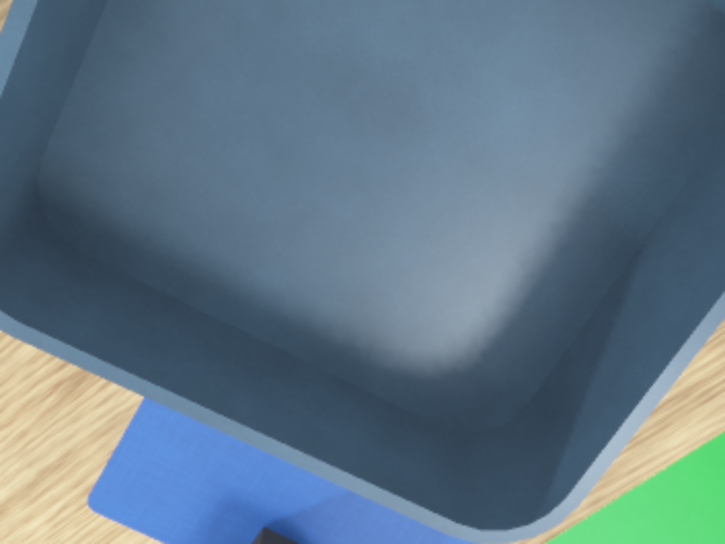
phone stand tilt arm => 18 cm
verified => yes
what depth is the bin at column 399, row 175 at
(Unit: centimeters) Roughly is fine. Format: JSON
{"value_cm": 36}
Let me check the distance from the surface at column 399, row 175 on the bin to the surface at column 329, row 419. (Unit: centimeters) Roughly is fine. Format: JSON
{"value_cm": 11}
